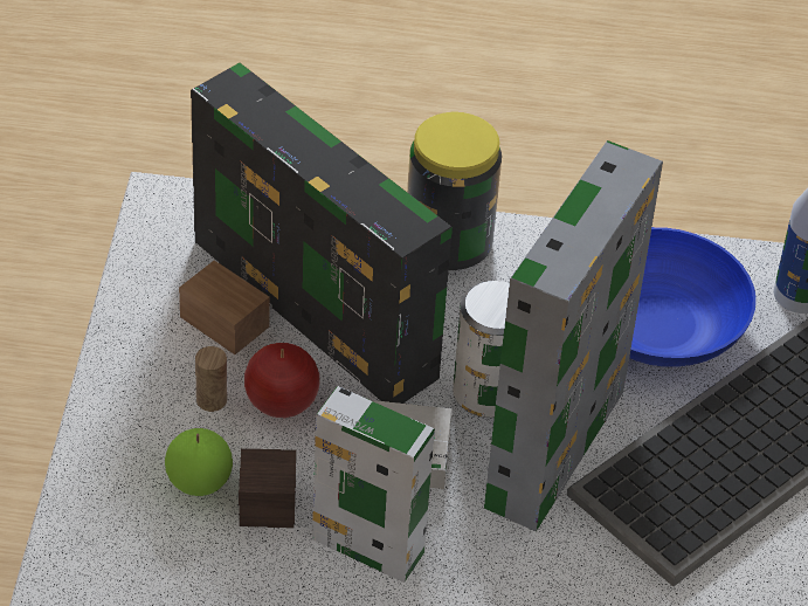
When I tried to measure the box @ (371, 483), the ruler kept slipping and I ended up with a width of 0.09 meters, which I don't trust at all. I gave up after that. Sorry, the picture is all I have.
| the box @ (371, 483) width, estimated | 0.1 meters |
